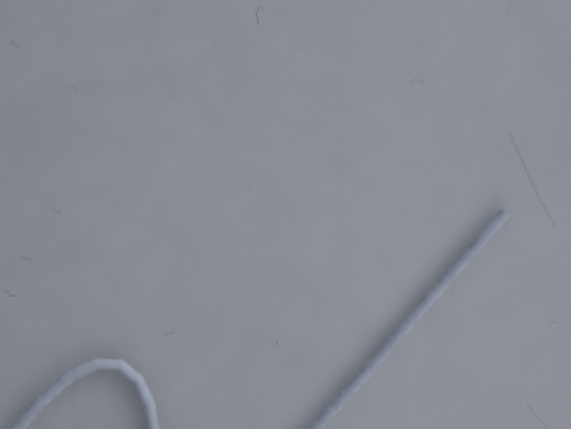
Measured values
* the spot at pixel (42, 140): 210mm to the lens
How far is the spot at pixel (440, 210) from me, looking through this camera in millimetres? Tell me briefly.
225mm from the camera.
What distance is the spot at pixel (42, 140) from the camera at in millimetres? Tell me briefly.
210mm, as you mentioned.
